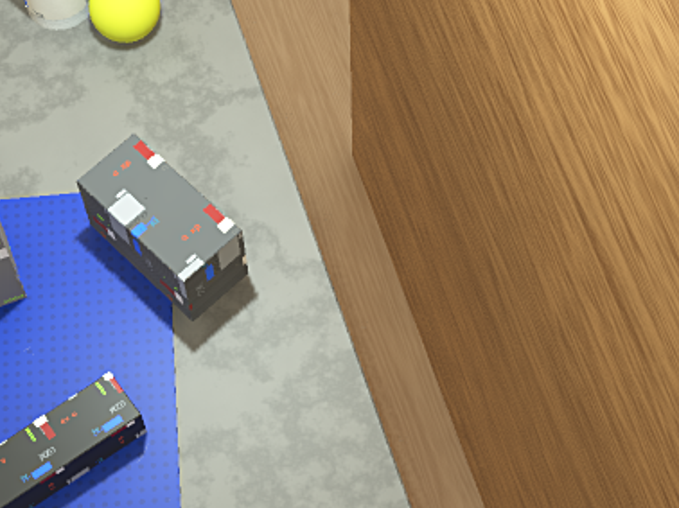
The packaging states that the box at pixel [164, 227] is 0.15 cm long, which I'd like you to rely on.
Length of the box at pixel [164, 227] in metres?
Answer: It looks closer to 0.15 m, so I'd double-check that 0.15 cm.
